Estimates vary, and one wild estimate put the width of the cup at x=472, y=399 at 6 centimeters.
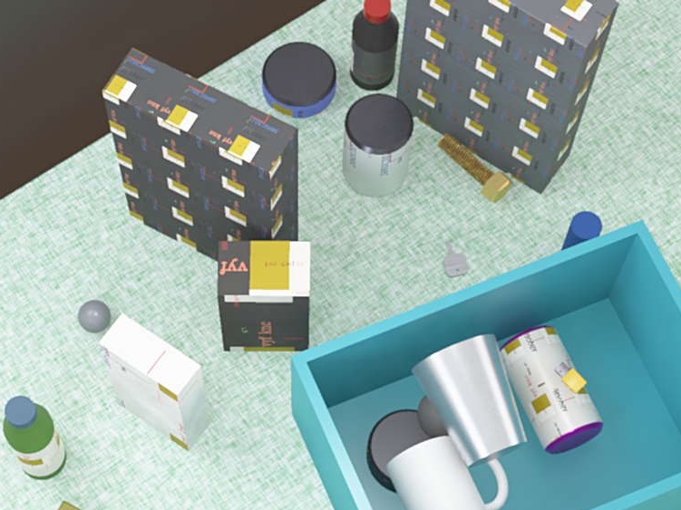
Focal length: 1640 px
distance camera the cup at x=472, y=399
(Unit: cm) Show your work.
Actual size ≈ 7.4 cm
Opposite edges: (438, 416), (510, 387)
Size in pixels = sqrt((510 - 438)^2 + (416 - 387)^2) = 78 px
Depth = focal length * actual size / size in pixels = 1640 * 7.4 / 78 = 155.6 cm
